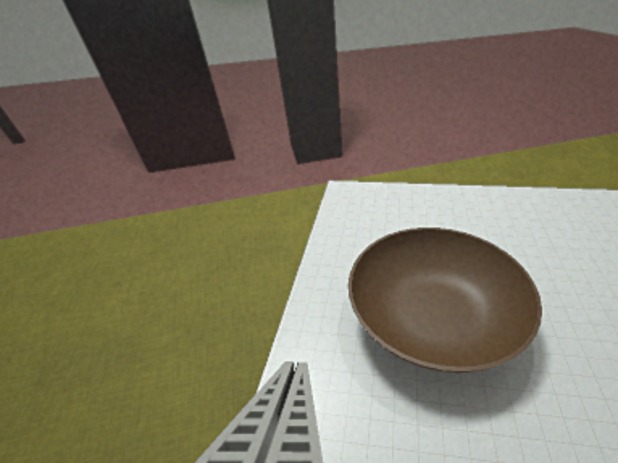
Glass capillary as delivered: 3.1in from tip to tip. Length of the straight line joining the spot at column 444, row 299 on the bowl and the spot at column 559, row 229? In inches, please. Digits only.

7.1

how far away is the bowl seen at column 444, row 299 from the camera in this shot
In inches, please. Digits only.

11

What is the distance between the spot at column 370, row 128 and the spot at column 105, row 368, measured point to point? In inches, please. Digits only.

88.9

